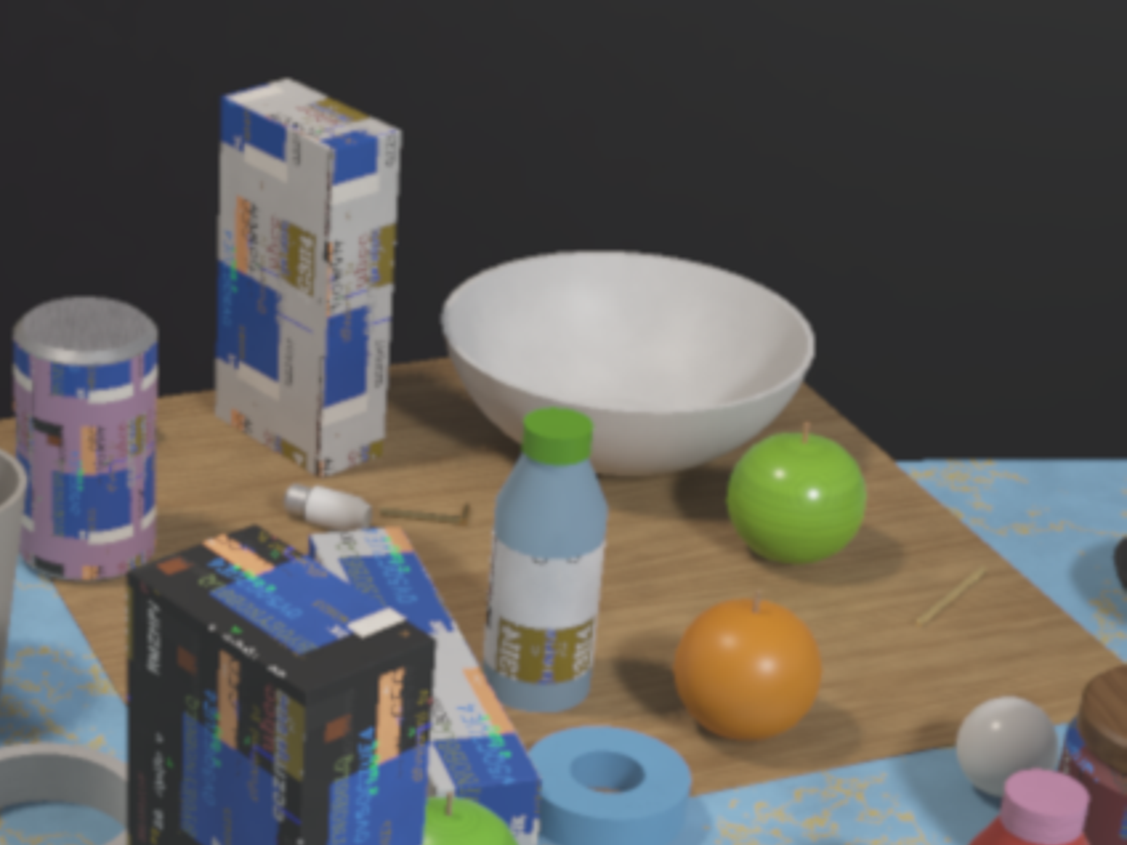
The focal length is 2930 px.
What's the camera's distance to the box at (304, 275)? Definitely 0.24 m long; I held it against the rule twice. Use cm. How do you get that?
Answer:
Real span = 24.0 cm, as given
Opposite edges: (292, 462), (313, 90)
Span in pixels = sqrt((313 - 292)^2 + (462 - 90)^2) = 373 px
Distance from the camera = focal length * real span / span in pixels = 2930 * 24.0 / 373 = 188.5 cm
